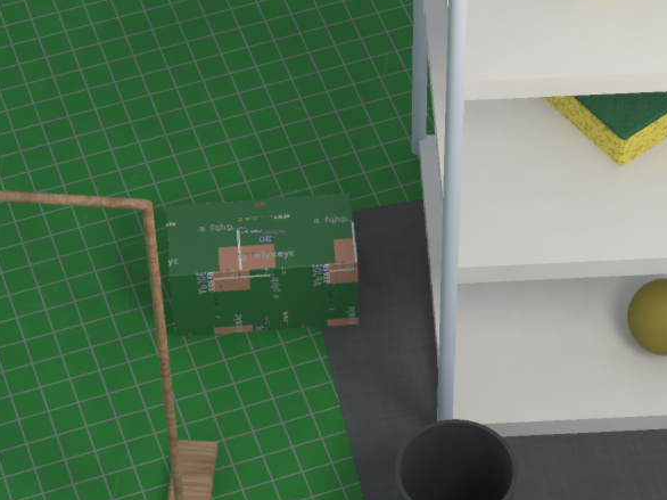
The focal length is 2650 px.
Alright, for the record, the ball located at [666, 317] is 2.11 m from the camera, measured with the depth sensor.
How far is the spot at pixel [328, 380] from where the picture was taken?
2.17 m
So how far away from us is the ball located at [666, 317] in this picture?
2.11 m
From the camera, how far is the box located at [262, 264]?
2.14 m
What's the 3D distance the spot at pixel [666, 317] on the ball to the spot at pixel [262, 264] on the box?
0.33 m
